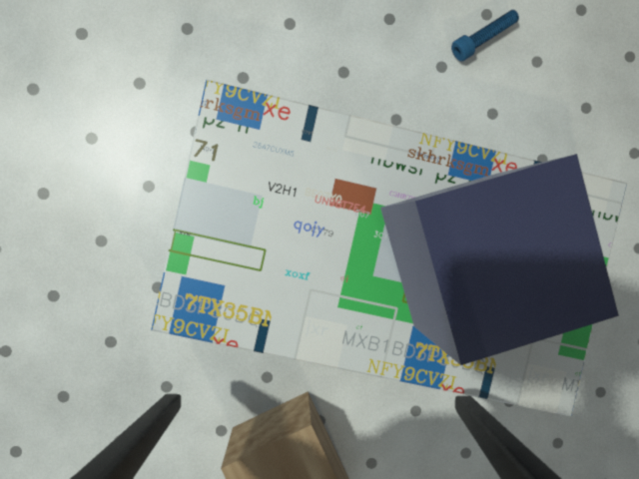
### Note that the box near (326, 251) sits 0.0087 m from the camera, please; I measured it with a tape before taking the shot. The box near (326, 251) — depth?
I think there's been a mix-up: it looks like 0.166 m, not 0.0087 m.

